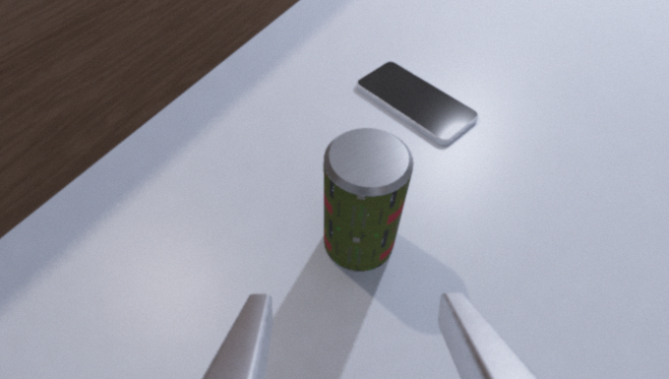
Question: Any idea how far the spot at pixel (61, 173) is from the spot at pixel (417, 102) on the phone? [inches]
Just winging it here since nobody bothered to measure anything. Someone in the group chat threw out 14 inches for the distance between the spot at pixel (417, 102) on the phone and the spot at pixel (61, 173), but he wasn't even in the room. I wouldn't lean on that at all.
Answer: 22.4

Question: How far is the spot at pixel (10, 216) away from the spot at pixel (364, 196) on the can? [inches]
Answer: 24.2

